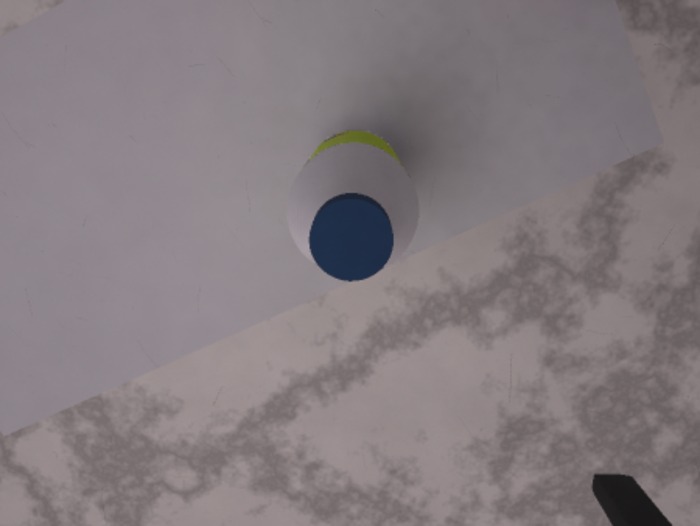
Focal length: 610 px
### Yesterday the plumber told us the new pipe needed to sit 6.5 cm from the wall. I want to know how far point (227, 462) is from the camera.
43.7 cm

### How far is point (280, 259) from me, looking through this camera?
39.3 cm

